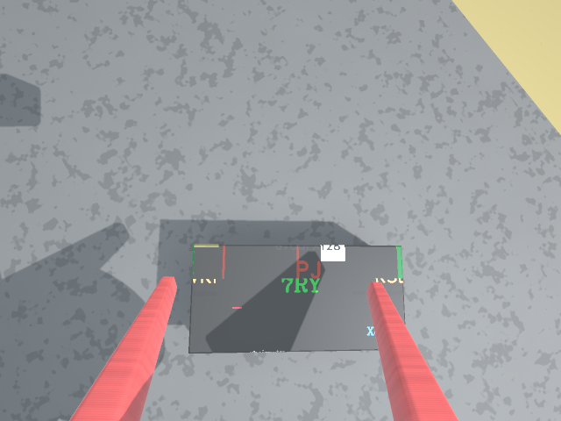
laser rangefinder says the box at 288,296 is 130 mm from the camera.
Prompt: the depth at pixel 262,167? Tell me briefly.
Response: The depth is 174 mm.

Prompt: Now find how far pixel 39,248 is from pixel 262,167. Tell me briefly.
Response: It comes to 124 mm.

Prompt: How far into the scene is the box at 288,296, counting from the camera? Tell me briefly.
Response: Using the given value, 130 mm.

